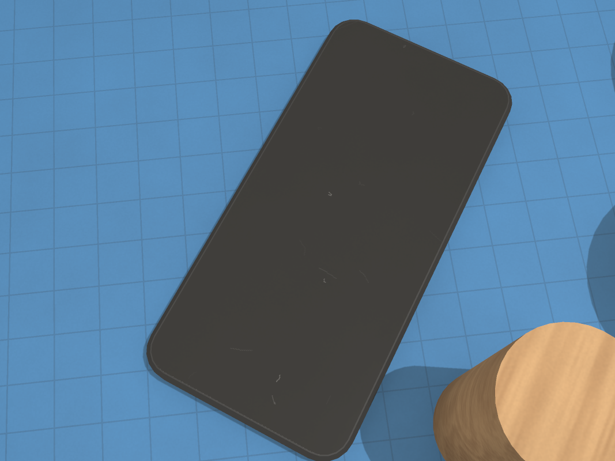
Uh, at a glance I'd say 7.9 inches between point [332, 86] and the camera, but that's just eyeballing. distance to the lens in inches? 11.1 inches
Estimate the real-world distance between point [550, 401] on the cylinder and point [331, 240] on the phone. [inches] 4.2 inches
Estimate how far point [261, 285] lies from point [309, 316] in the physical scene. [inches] 0.8 inches
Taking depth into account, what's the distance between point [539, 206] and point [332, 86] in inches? 3.5 inches
